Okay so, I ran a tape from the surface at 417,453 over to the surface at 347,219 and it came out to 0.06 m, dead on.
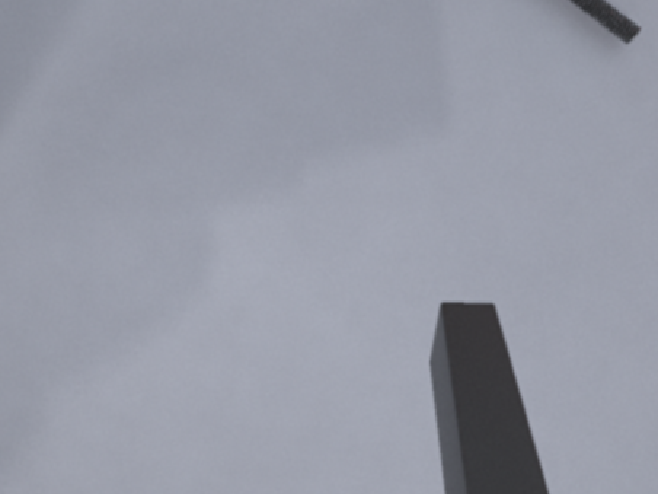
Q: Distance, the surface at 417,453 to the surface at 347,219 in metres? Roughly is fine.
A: 0.06 m
